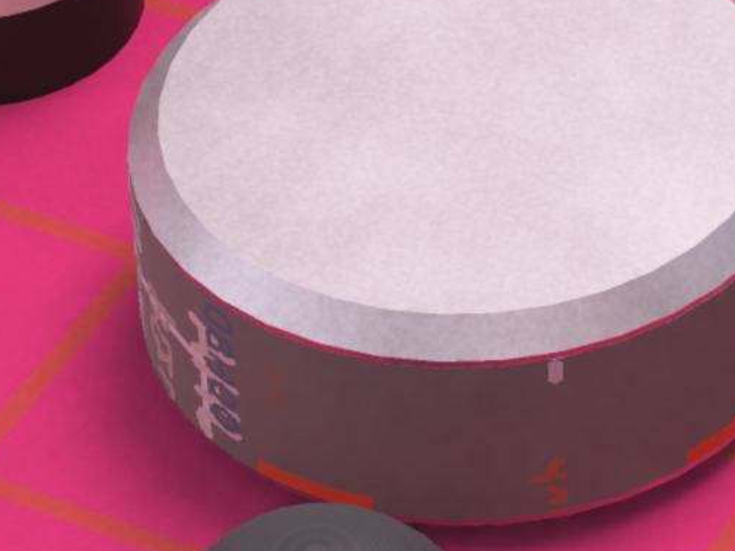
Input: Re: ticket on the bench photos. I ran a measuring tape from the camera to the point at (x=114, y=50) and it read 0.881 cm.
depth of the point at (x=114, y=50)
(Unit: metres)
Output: I think there's been a mix-up: it looks like 0.881 m, not 0.881 cm.
